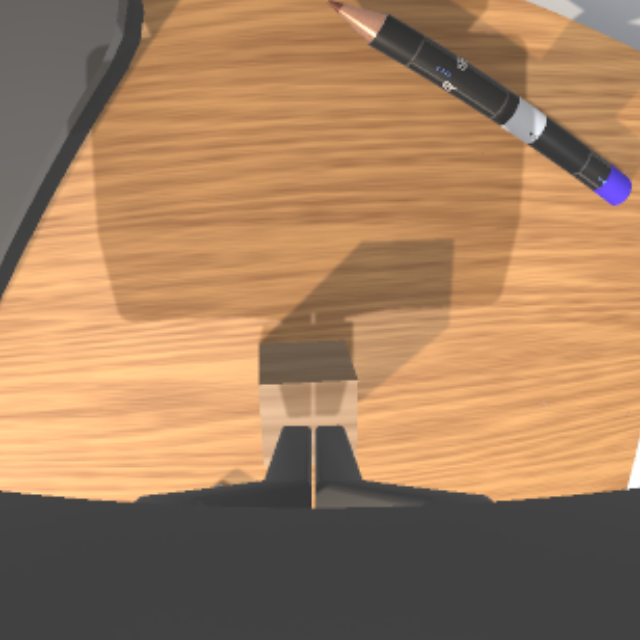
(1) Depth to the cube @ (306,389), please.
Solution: The depth is 0.15 meters.
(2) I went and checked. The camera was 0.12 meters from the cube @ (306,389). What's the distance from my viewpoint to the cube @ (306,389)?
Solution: 0.12 meters, going by the figure you gave.
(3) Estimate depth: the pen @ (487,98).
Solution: 0.113 meters.
